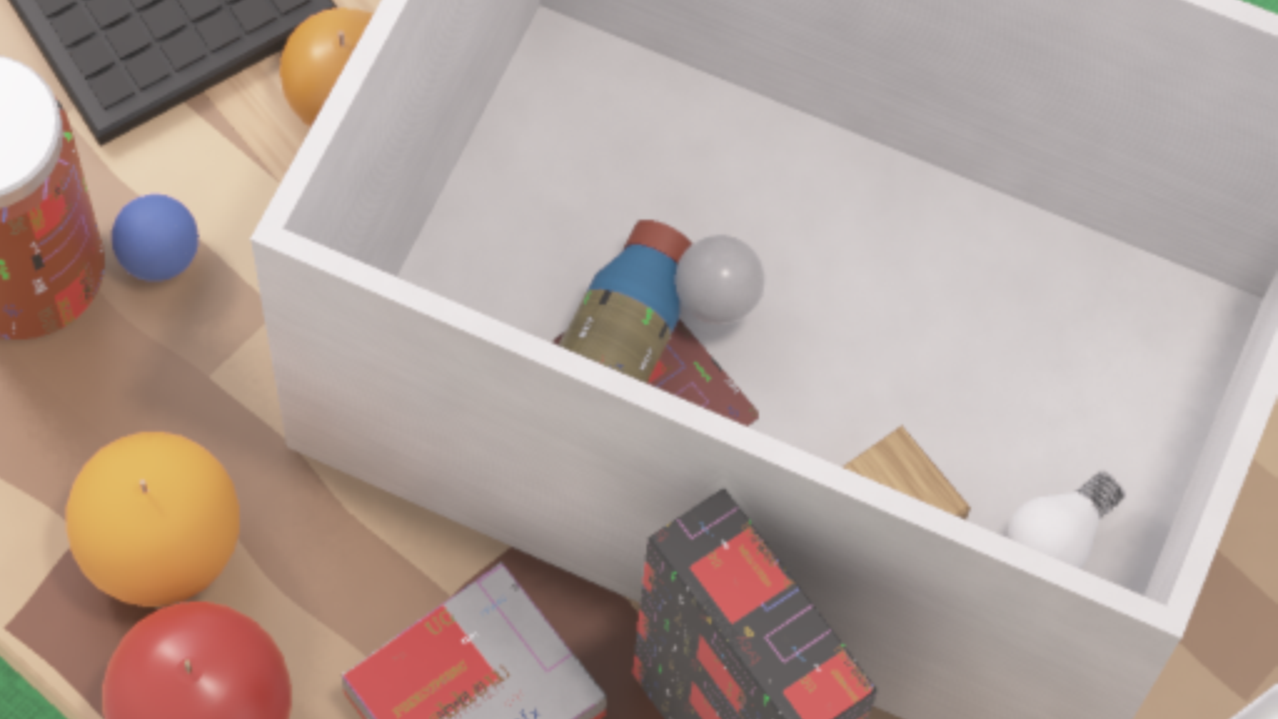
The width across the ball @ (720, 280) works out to 0.04 meters.
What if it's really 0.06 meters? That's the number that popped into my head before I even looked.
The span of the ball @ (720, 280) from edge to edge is 0.04 meters.
